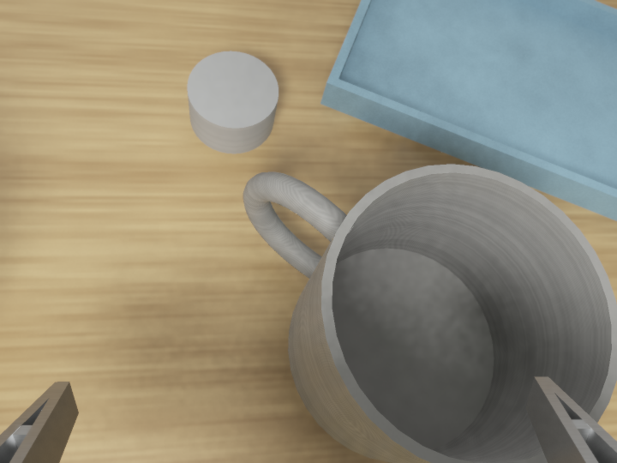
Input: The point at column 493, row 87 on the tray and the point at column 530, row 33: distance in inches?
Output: About 1.8 in.
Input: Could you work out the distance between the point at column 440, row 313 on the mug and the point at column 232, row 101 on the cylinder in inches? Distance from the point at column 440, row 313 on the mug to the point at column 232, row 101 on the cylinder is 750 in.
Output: Roughly 5 in. The 750 in figure must have the wrong number or unit.
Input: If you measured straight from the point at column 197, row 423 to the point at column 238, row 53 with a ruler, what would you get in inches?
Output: Roughly 6.1 in.
